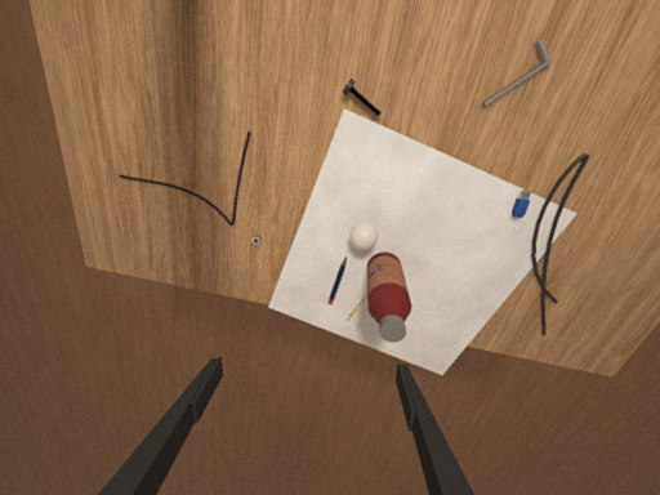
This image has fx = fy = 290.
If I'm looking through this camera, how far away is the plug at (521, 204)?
15.9 inches
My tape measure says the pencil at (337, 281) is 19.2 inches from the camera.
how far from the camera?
19.2 inches
